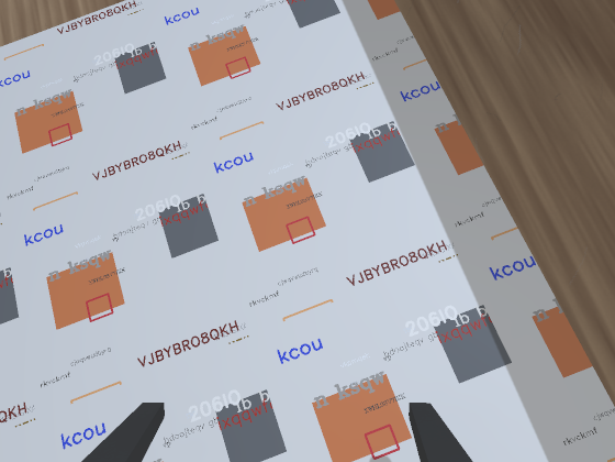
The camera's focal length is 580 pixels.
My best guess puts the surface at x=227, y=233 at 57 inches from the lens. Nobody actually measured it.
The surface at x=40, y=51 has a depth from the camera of 8.7 inches.
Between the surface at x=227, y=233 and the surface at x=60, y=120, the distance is 3.1 inches.
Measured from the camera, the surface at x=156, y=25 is 8.5 inches away.
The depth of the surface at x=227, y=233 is 7.2 inches.
